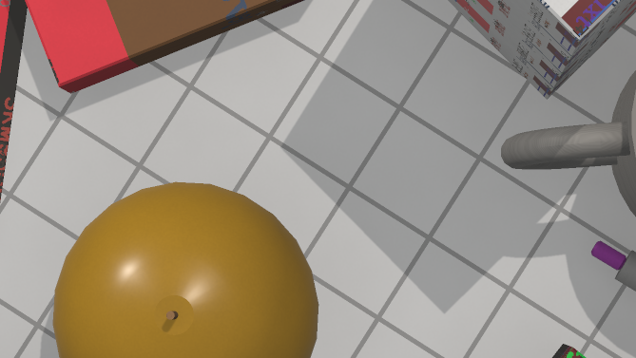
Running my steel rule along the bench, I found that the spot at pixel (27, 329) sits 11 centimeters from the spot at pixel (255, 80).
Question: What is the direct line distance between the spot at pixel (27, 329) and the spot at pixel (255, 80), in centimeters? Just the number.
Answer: 11

